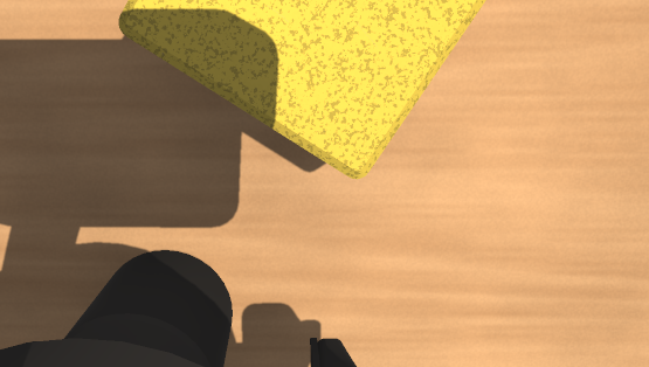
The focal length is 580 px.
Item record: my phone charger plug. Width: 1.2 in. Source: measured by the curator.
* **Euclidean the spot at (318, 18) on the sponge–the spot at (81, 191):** 3.3 in
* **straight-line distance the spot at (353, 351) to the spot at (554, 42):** 3.8 in
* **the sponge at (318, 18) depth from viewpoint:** 4.4 in
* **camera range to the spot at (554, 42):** 6 in
